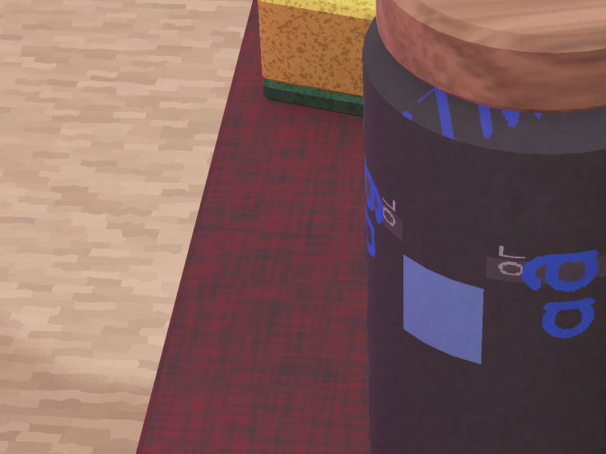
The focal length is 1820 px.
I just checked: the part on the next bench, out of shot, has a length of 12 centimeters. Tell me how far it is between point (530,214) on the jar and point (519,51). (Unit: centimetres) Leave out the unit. 3.1
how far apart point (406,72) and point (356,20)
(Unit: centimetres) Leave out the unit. 19
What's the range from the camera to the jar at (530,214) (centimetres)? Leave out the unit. 30.2
